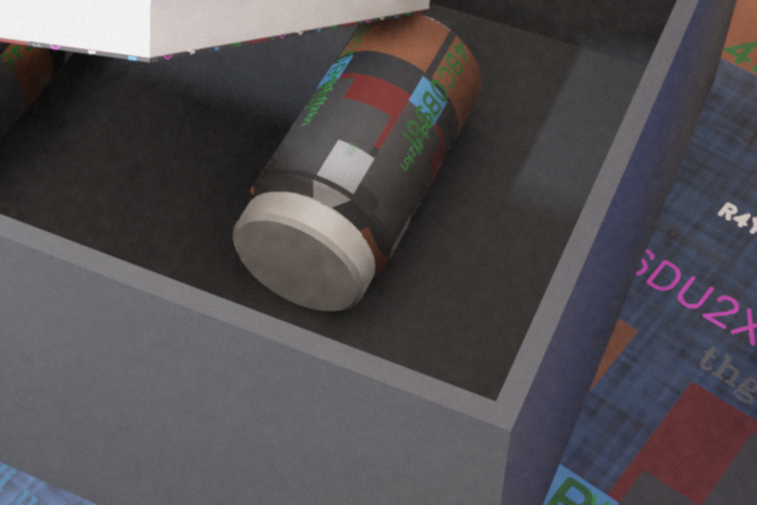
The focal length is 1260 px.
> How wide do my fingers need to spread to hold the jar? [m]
Approximately 0.06 meters.
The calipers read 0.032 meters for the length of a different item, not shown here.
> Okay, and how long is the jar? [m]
It's 0.131 meters long.
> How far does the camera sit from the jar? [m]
The depth is 0.48 meters.
